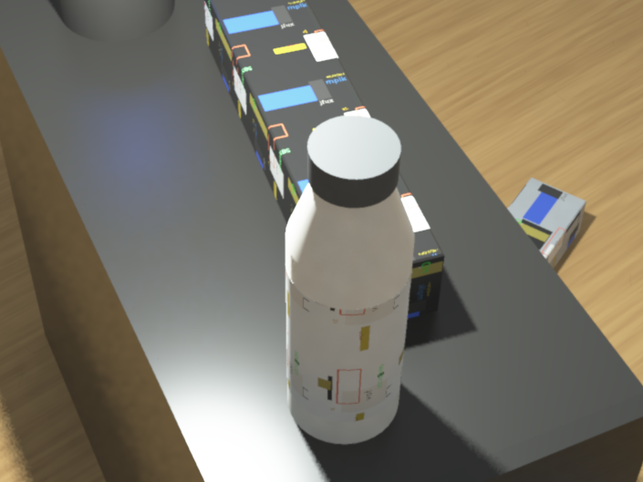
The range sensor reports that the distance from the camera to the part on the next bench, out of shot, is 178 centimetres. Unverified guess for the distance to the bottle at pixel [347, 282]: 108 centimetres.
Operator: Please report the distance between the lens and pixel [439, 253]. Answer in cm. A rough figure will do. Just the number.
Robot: 52
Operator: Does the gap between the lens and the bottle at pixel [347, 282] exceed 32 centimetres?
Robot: Yes.
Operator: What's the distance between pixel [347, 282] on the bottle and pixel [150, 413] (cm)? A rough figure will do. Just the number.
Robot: 17
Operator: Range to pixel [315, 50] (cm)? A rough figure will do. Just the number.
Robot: 61
